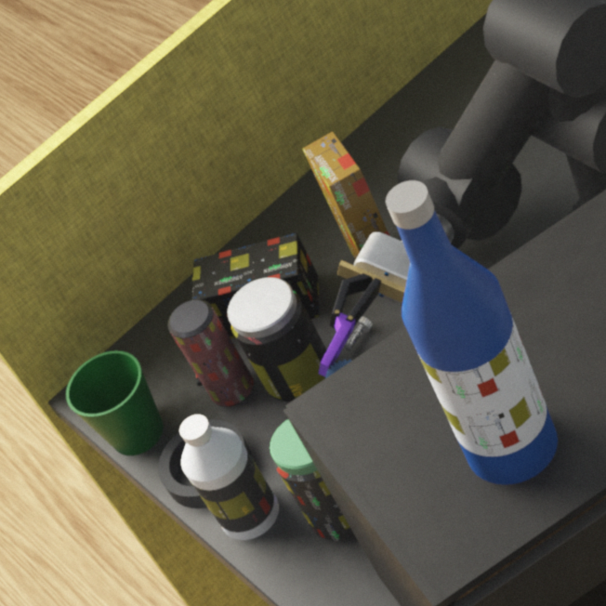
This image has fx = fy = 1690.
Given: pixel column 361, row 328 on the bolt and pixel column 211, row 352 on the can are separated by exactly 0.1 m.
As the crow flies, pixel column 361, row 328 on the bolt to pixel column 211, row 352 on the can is 0.1 m.
